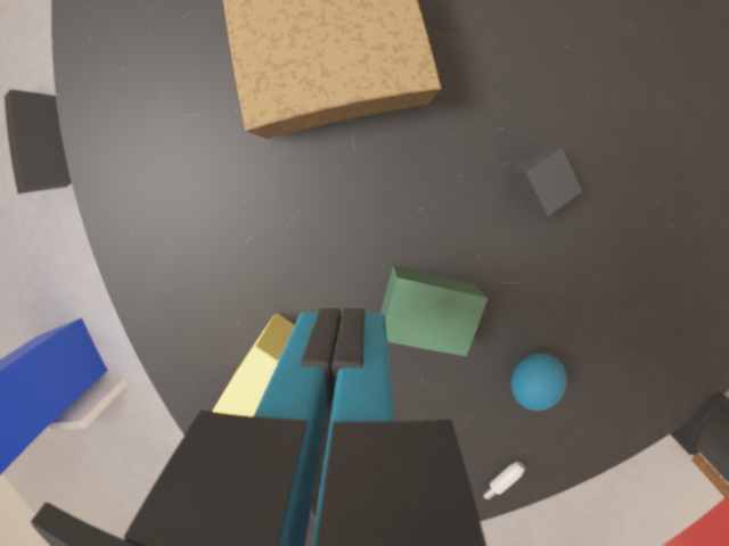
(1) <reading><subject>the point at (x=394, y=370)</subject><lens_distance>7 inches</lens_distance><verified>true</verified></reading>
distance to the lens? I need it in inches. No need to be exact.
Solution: 7 inches
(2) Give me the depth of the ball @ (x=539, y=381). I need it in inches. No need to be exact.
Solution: ~6 inches
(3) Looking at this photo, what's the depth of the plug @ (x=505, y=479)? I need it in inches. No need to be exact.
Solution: ~8 inches
